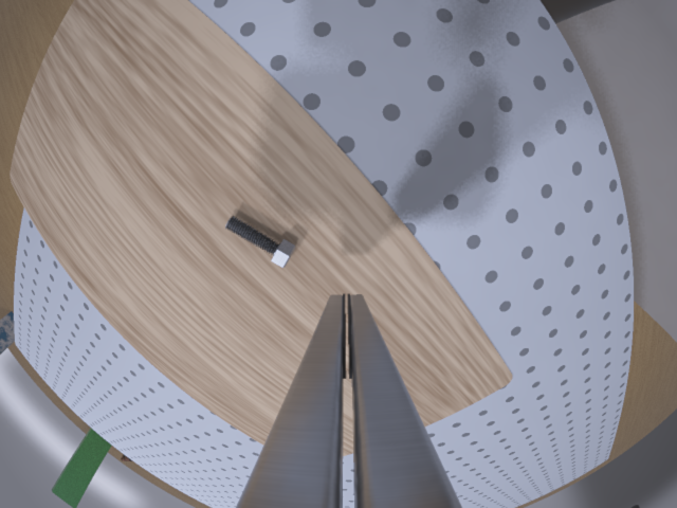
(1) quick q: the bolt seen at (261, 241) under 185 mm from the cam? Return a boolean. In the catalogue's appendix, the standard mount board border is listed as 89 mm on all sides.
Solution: True
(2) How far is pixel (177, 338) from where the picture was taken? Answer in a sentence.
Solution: The camera is 186 mm from pixel (177, 338).
